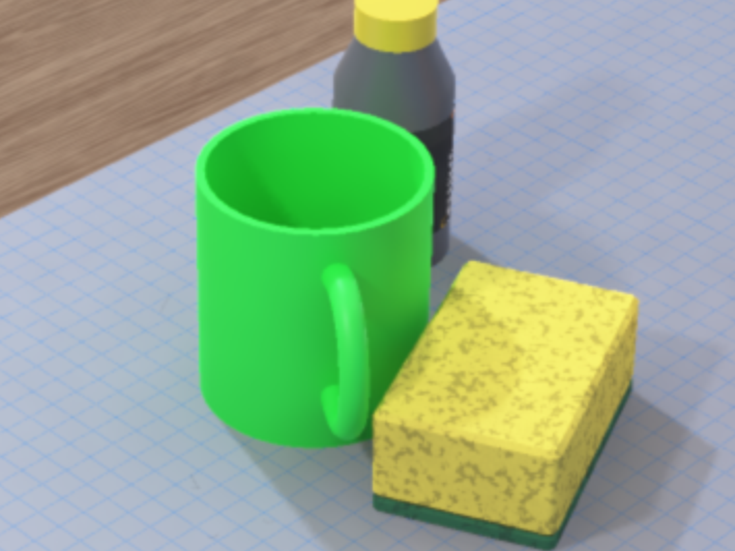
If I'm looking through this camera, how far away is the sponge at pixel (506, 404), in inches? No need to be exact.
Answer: Its depth is about 38 in.
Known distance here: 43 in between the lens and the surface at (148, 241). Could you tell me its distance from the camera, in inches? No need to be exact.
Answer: 43 in, going by the figure you gave.
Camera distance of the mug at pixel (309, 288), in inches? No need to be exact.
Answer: The camera is 37 in from the mug at pixel (309, 288).
